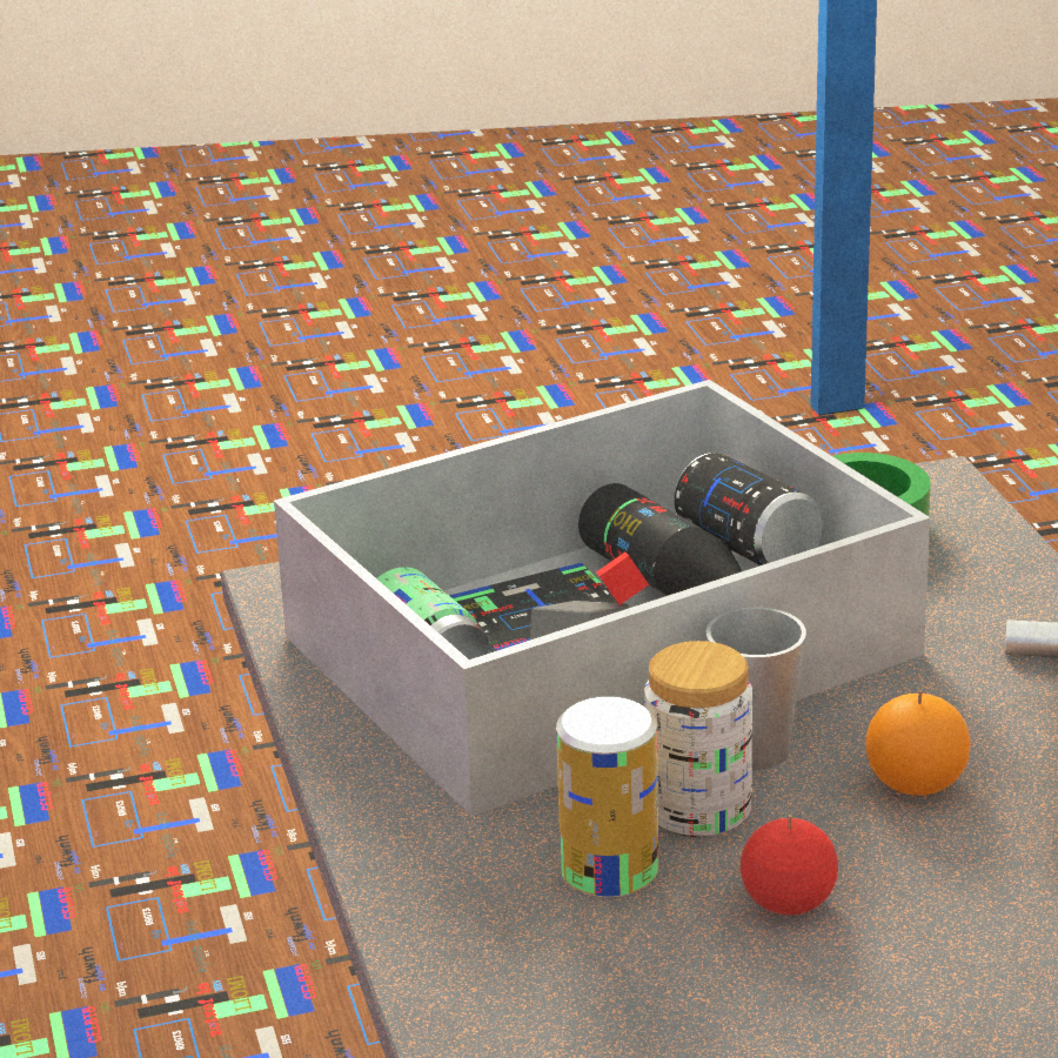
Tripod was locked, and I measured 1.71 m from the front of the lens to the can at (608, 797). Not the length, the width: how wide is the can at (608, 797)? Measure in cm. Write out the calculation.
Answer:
Distance from the camera: about 171.0 cm, as given
Edges: (558, 798), (657, 796)
Size in pixels = sqrt((657 - 558)^2 + (798 - 796)^2) = 99 px
Focal length: about 2600 px
Real size = distance from the camera * size in pixels / focal length = 171.0 * 99 / 2600 = 6.5 cm
